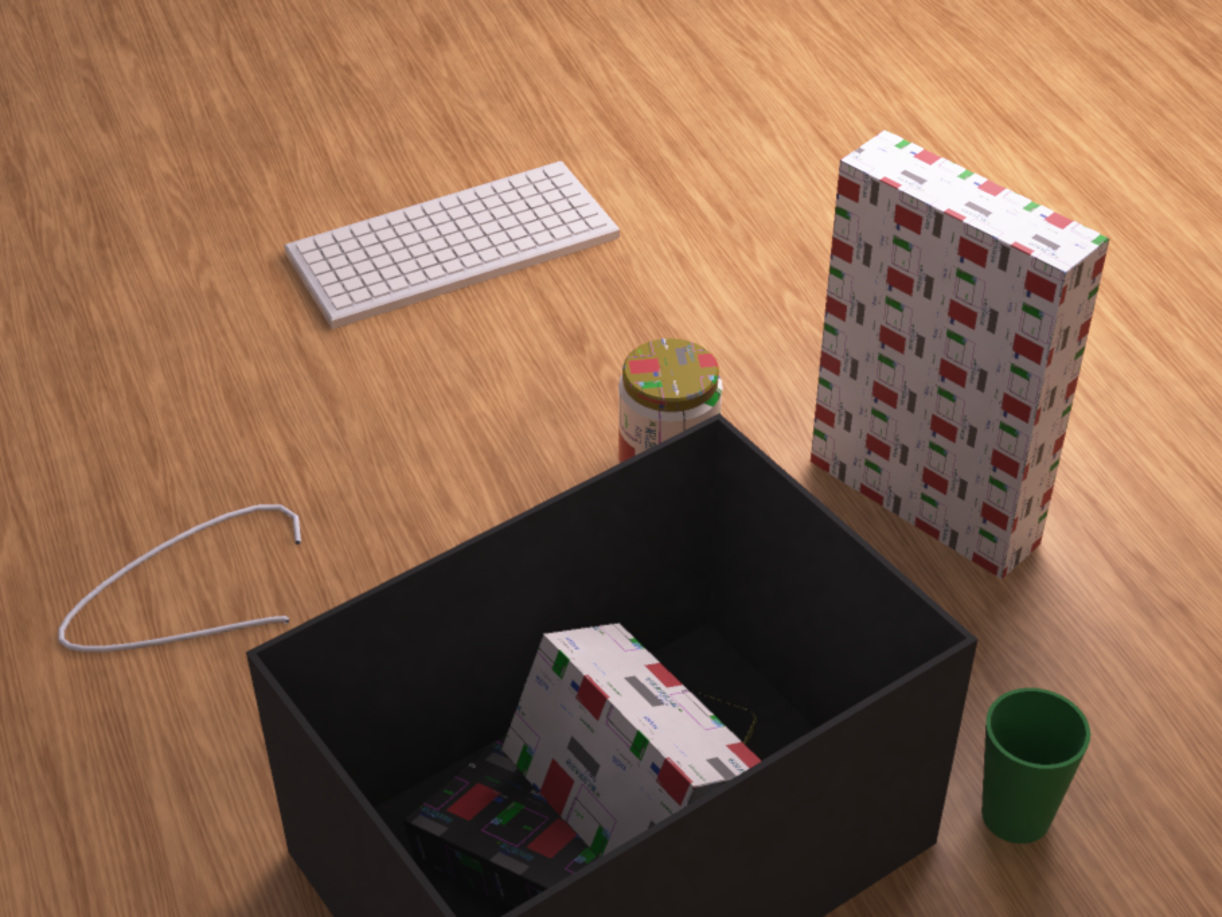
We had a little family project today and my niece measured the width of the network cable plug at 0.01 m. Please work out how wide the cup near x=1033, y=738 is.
0.06 m
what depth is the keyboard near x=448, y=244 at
1.83 m
